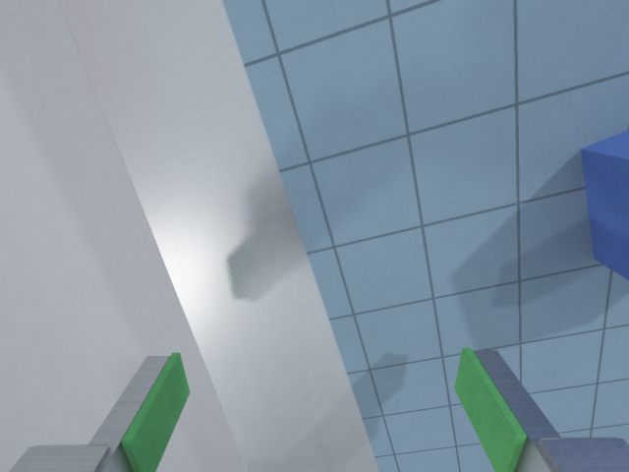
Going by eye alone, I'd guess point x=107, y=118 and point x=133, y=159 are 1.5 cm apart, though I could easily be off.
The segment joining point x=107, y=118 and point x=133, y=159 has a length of 1.2 cm.
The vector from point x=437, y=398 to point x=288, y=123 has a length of 12 cm.
